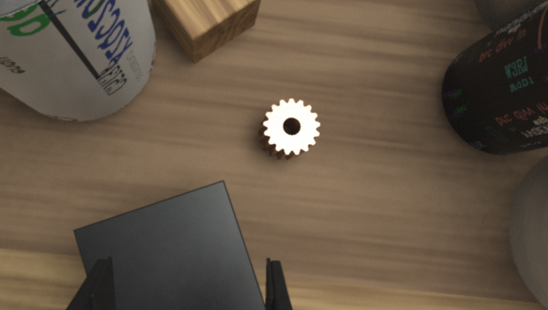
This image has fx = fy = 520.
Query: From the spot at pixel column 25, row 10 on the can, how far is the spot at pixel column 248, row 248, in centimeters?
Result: 14.2 cm
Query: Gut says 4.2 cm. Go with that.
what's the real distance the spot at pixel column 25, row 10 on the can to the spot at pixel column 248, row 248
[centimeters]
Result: 14.2 cm
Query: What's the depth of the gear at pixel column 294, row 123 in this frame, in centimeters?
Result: 21.8 cm
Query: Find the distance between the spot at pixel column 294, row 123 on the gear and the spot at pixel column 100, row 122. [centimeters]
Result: 8.4 cm
